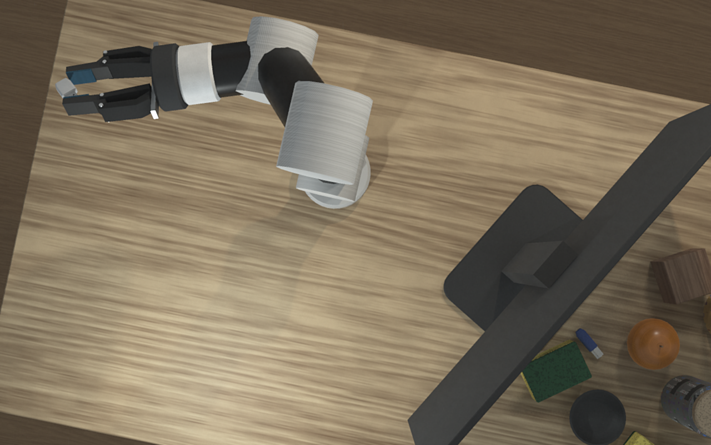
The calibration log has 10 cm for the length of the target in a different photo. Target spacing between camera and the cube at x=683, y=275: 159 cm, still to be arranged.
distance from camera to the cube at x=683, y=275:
145 cm
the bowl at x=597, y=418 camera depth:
150 cm
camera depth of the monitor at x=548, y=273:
123 cm
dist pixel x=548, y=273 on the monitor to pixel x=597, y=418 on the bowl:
37 cm
